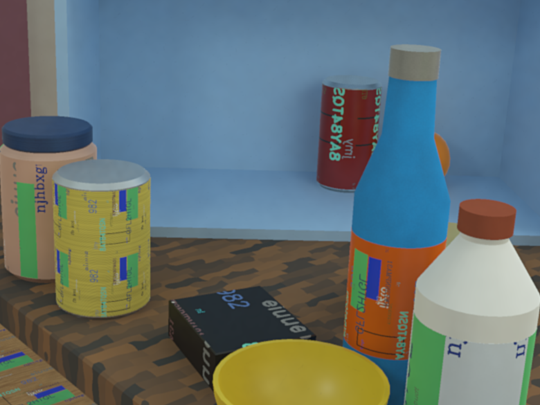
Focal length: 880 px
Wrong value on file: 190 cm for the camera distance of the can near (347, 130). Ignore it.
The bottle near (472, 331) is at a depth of 46 cm.
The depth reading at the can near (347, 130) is 95 cm.
